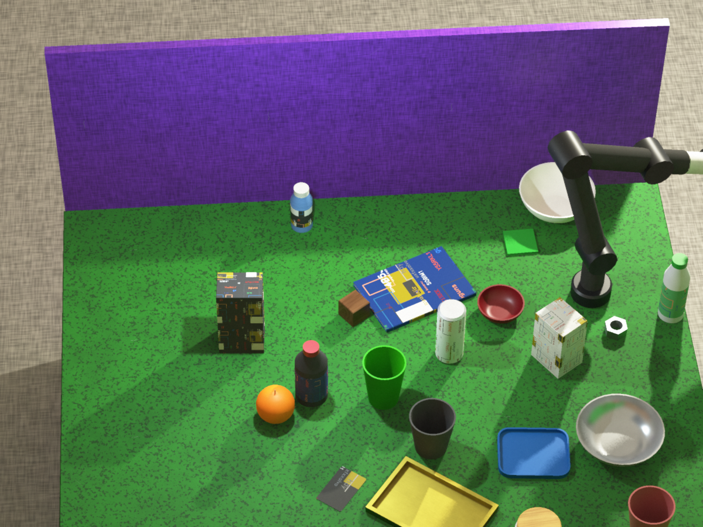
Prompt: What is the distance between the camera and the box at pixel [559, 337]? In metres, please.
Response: 4.21

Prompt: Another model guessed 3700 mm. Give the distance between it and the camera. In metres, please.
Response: 4.21

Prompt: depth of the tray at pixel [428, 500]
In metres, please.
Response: 4.11

